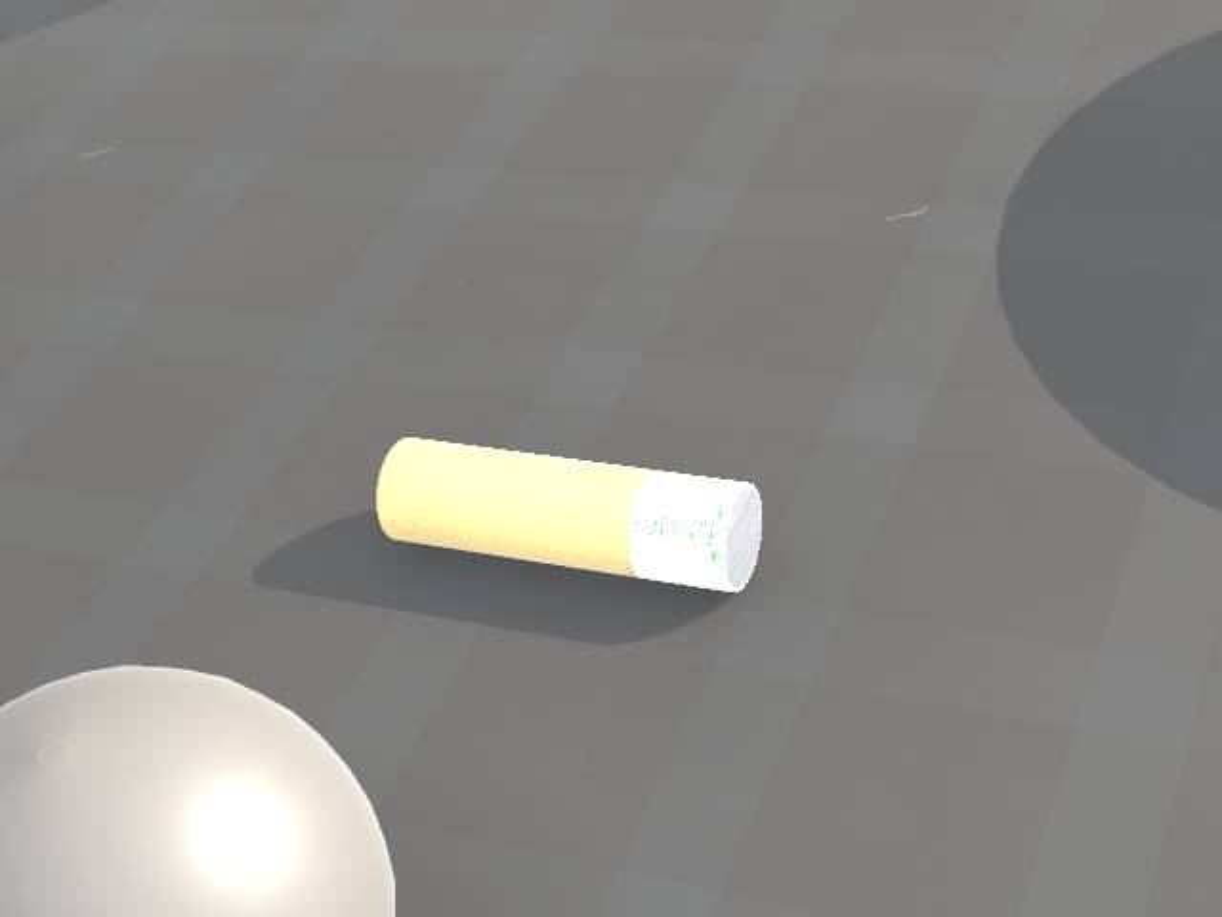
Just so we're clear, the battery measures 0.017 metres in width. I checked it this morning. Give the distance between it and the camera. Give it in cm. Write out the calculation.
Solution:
Actual span = 1.7 cm (your figure)
Edge pixels: (561, 563), (576, 461)
Span in the image = √((576 - 561)² + (563 - 461)²) = 103 px
Focal length ≈ 2060 px
Distance from the camera = focal length × actual span / span in the image = 2060 × 1.7 / 103 = 34.0 cm
